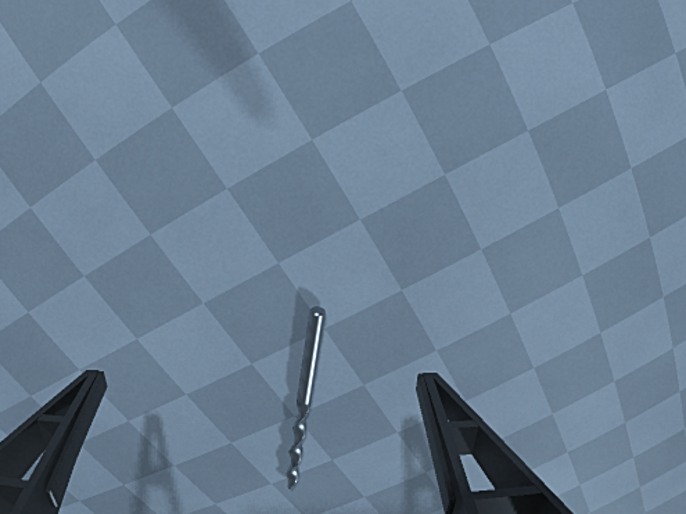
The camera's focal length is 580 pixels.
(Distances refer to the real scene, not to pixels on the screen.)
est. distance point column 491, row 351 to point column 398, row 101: 72 mm
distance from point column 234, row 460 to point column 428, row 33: 129 mm
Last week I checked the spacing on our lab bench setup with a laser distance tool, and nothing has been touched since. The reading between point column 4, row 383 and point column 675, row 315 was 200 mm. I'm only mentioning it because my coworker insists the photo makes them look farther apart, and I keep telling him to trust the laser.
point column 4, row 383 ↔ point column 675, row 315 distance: 200 mm
